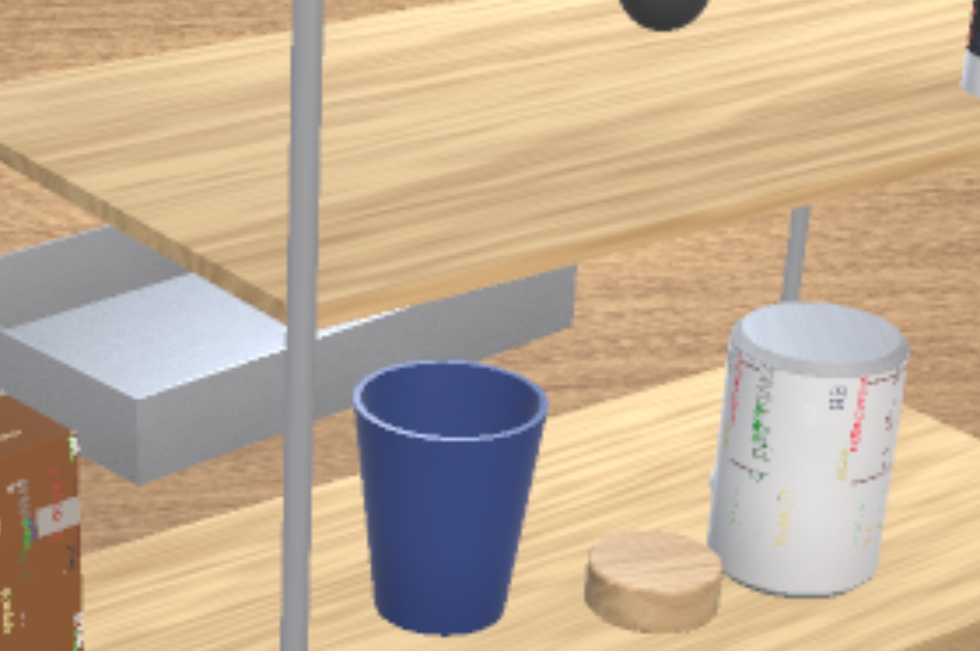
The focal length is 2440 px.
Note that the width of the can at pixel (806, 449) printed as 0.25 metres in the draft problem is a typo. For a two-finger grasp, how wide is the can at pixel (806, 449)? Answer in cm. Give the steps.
Distance ≈ 102.5 cm
Endpoints: (718, 440), (892, 460)
Span in pixels = √((892 - 718)² + (460 - 440)²) = 175 px
Physical span = distance × span in pixels / focal length = 102.5 × 175 / 2440 = 7.4 cm
